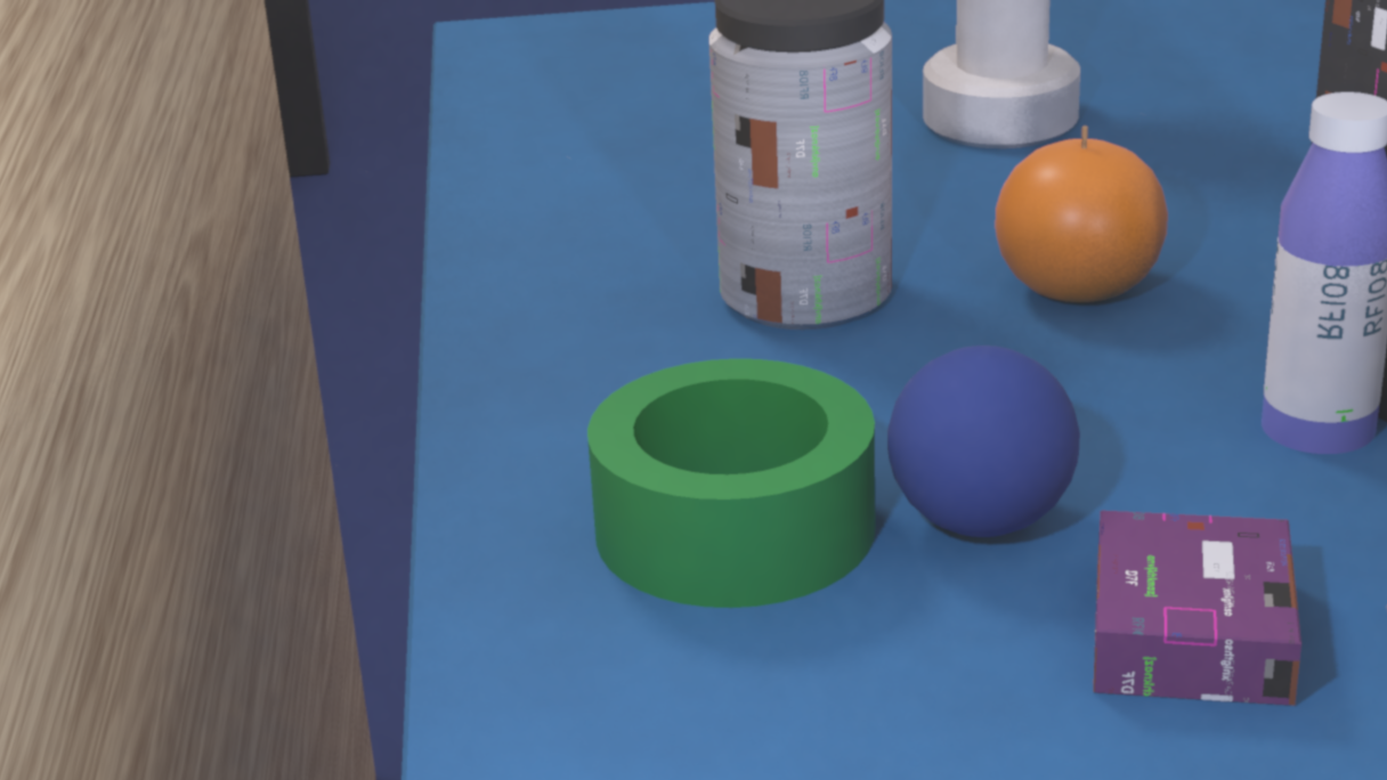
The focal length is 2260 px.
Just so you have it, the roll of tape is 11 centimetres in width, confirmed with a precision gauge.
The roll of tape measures 11 centimetres across.
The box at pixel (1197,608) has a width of 7 centimetres.
